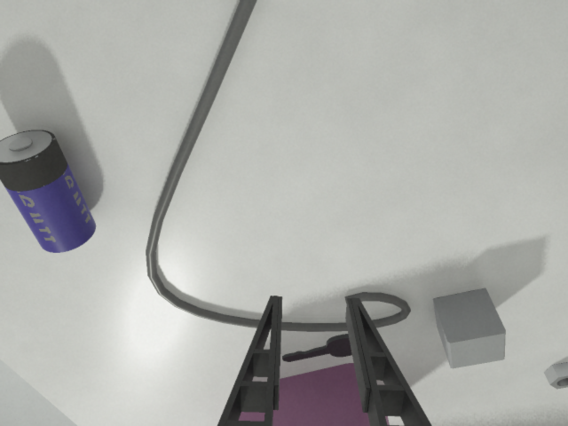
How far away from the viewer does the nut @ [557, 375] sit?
Roughly 322 mm.
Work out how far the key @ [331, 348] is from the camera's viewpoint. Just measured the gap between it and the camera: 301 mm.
301 mm.
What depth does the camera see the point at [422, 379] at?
Roughly 339 mm.
